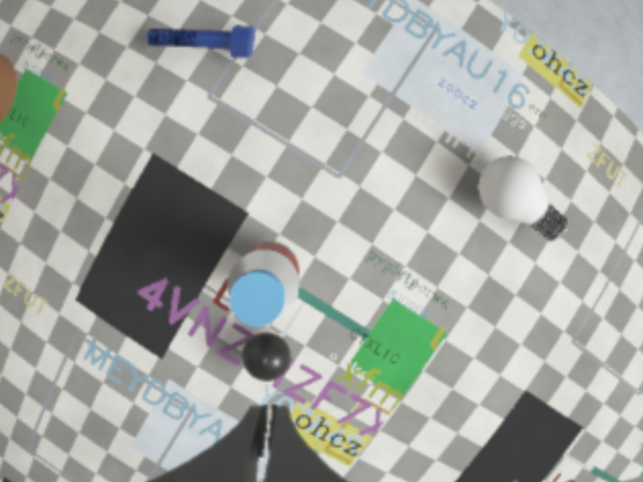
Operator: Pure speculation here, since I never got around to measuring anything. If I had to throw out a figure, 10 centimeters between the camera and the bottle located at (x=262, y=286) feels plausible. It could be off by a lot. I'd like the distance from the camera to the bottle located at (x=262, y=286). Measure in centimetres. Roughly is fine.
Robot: Looks like 24 centimeters.
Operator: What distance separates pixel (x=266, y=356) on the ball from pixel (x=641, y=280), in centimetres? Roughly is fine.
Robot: 37 centimeters
